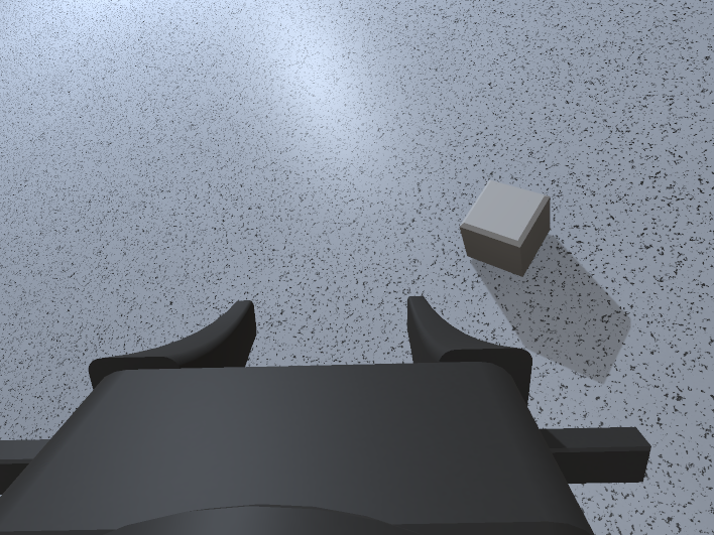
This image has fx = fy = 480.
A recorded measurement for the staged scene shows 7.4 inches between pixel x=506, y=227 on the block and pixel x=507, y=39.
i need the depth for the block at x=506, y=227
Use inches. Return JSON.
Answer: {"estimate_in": 8.9}
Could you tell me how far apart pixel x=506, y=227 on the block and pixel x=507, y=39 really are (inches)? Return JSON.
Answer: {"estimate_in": 7.4}
